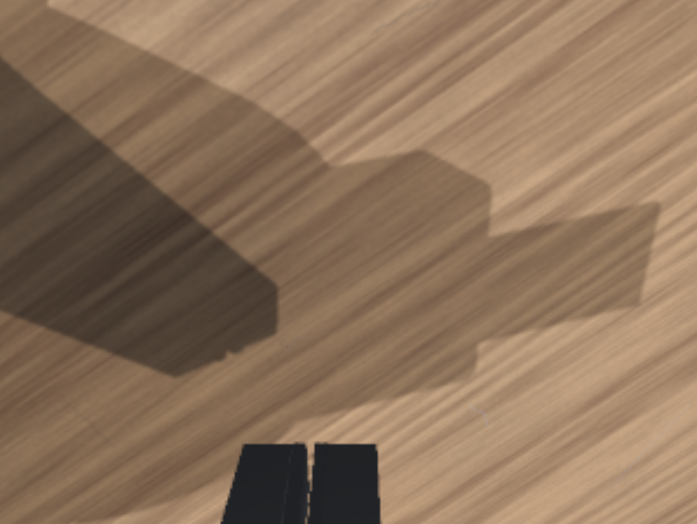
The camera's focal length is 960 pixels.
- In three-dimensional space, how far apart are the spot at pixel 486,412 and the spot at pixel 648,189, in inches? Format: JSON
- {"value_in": 1.6}
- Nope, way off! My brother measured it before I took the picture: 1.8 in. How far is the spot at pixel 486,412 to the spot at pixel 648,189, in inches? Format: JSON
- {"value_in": 1.8}
